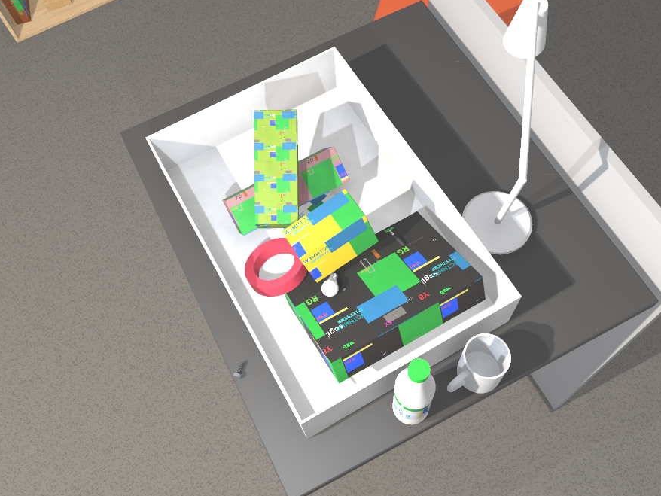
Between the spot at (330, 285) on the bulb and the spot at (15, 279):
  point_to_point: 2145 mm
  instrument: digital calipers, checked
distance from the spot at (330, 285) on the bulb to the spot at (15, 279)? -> 2145 mm
